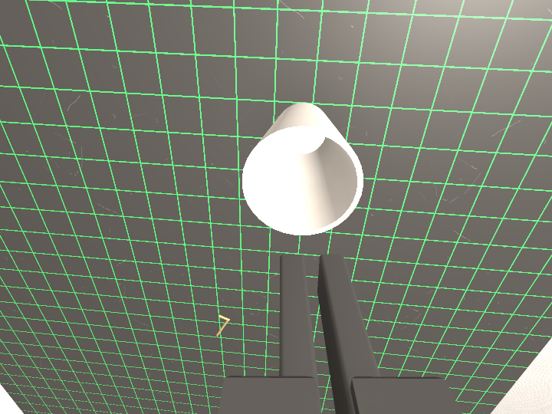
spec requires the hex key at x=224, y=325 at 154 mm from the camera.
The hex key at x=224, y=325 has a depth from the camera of 390 mm.
